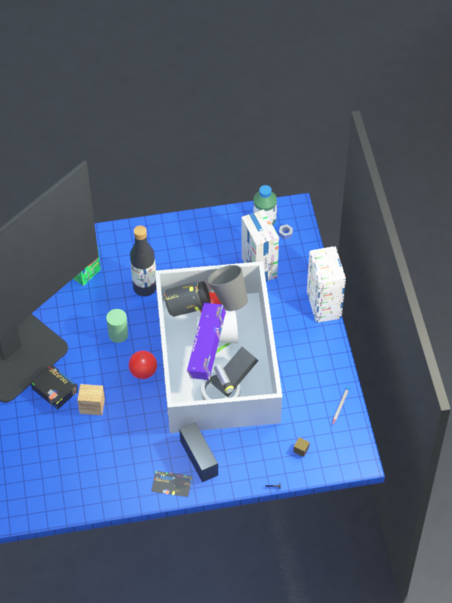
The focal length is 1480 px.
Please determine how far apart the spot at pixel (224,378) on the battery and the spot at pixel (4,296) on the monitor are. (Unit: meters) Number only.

0.54

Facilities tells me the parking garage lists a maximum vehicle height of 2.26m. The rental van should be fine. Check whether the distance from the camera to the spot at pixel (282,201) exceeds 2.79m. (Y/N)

Y.

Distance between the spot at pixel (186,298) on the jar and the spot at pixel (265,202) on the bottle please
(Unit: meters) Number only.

0.36

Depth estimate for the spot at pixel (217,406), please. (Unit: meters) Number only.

3.37

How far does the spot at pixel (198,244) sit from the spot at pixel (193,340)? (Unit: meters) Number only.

0.29

